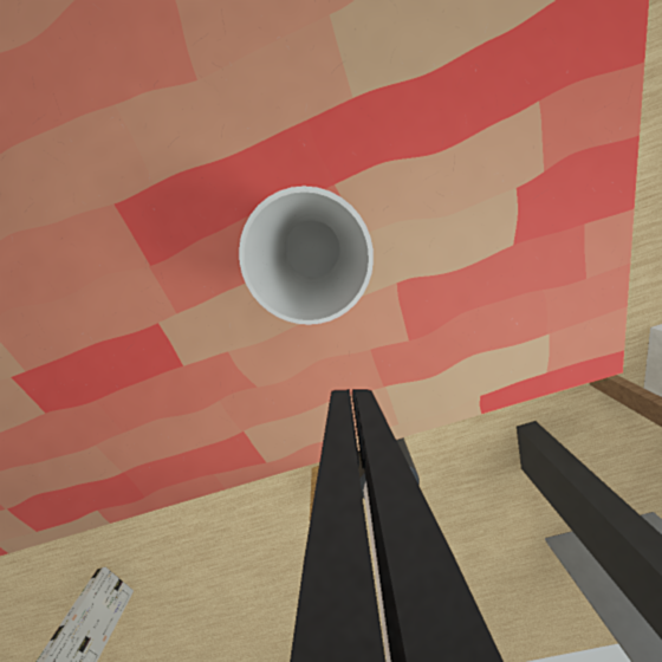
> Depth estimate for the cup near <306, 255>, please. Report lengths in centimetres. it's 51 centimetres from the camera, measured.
51 centimetres
